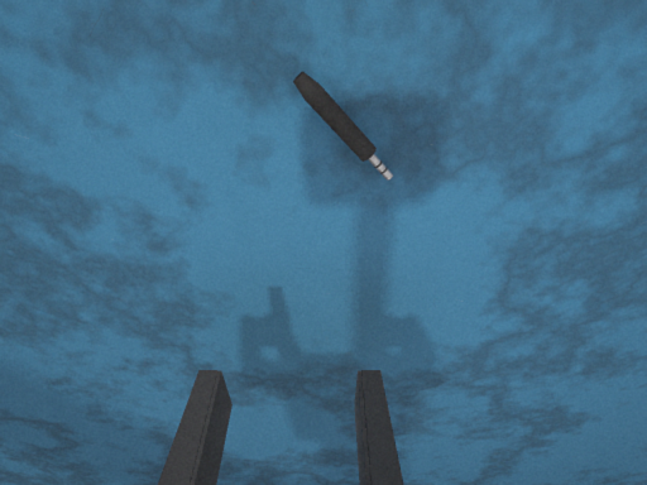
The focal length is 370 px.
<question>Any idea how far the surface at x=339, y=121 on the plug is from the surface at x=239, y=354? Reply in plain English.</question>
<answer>~168 millimeters</answer>
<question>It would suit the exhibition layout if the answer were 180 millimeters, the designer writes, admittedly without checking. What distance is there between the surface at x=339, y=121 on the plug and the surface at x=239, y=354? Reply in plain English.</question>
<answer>About 168 millimeters apart.</answer>
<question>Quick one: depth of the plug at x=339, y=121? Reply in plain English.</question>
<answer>It's 131 millimeters away.</answer>
